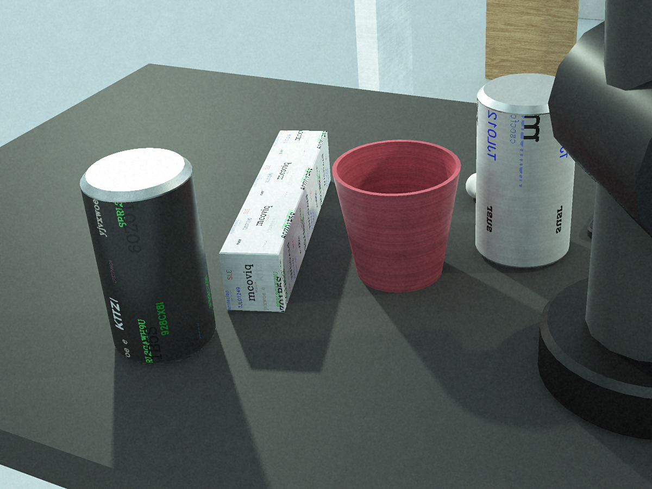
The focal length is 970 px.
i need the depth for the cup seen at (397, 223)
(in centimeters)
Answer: around 62.3 cm
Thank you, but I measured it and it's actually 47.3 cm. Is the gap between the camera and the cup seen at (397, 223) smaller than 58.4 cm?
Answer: yes
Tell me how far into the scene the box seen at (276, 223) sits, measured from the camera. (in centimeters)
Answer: around 50.2 cm
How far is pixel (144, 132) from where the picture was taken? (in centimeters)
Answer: around 70.7 cm
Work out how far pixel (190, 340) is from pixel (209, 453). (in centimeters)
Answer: around 6.9 cm
